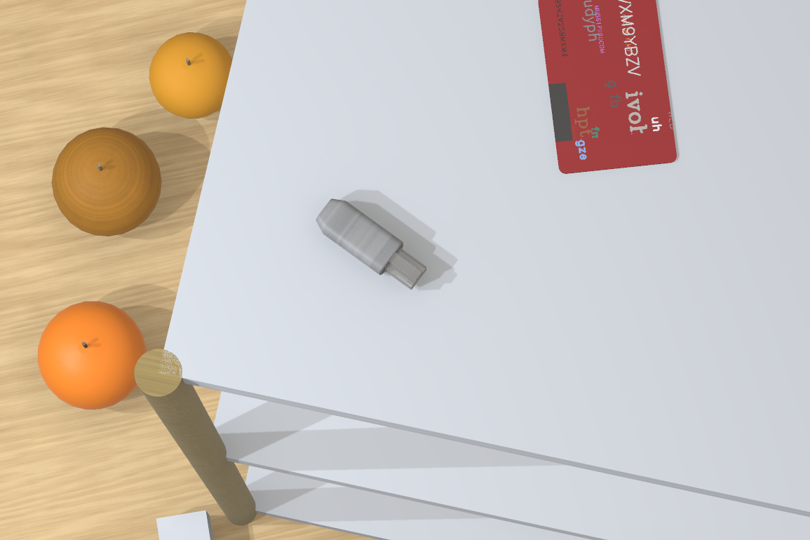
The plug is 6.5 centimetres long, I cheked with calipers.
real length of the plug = 6.5 centimetres.
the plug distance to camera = 128.7 centimetres.
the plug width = 2.1 centimetres.
